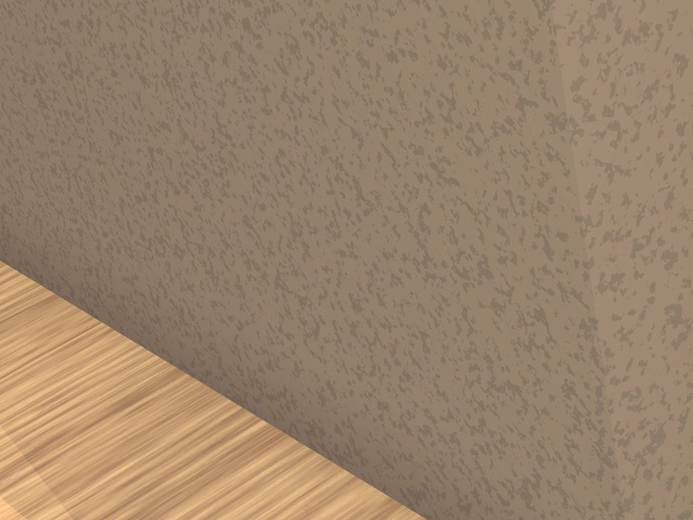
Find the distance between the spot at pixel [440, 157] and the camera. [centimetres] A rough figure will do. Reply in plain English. About 46 cm.
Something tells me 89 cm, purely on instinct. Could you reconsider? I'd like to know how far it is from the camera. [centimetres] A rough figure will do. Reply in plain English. That's 46 cm.
